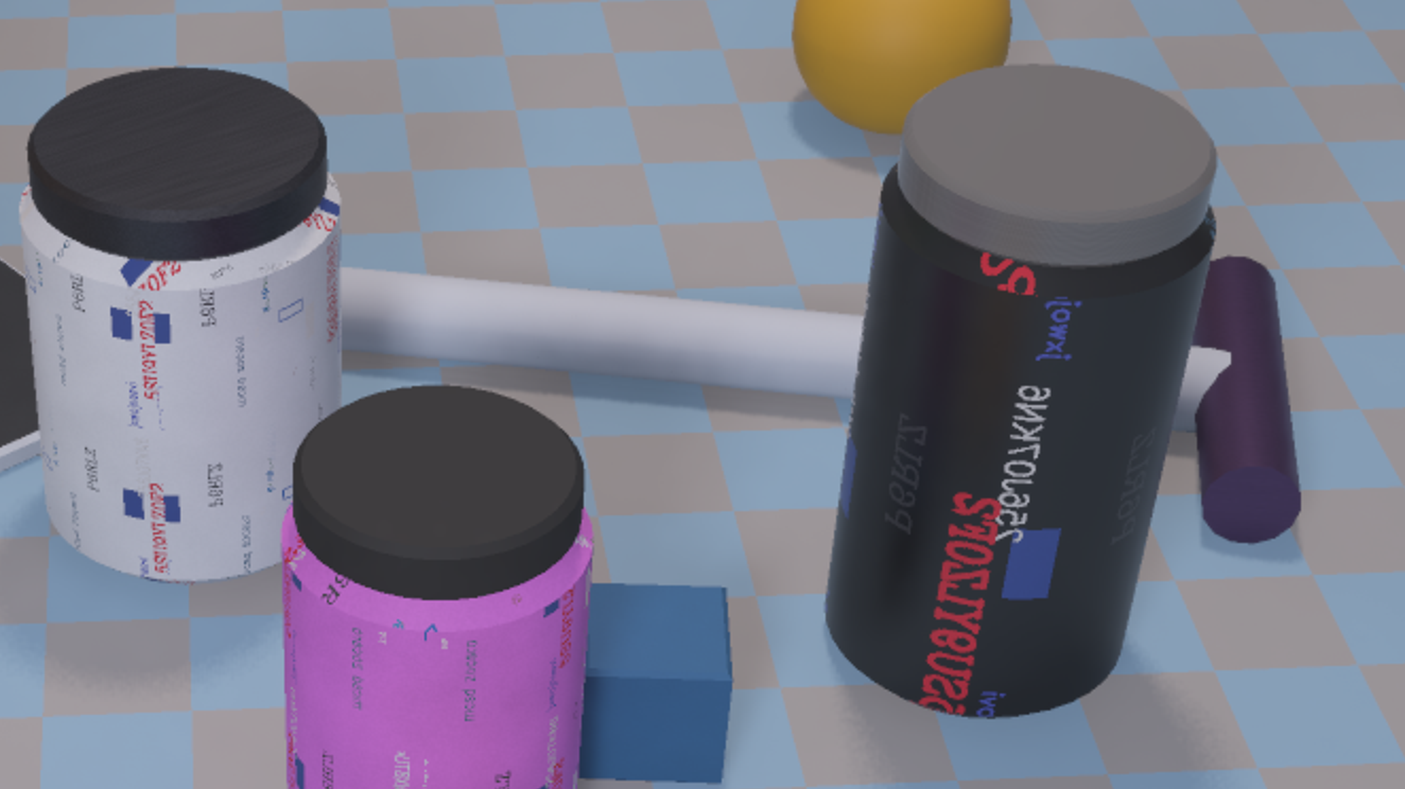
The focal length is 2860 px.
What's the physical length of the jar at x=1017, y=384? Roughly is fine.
Approximately 16 centimetres.
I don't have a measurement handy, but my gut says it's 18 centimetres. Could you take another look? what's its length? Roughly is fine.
Approximately 16 centimetres.
